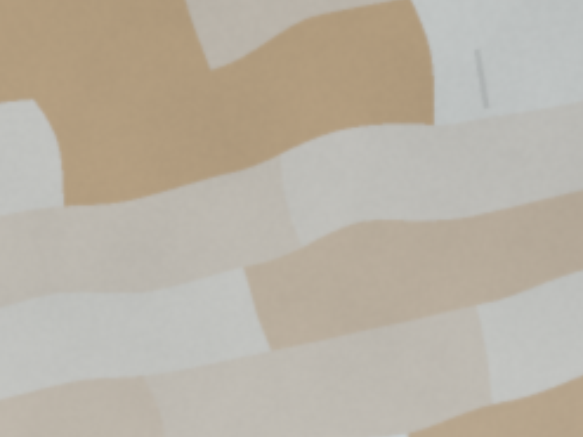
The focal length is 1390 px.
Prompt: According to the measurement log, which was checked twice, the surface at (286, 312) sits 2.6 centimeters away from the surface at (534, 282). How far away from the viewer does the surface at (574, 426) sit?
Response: roughly 15.6 centimeters

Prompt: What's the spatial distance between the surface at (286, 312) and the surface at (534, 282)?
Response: 2.6 centimeters

